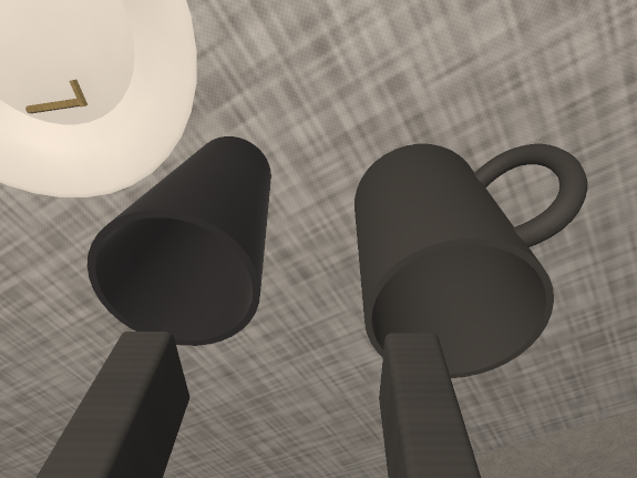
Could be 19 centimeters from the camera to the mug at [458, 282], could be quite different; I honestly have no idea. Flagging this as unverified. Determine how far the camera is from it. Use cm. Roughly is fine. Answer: Roughly 24 centimeters.
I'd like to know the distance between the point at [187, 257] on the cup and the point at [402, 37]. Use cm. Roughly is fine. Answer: Roughly 16 centimeters.
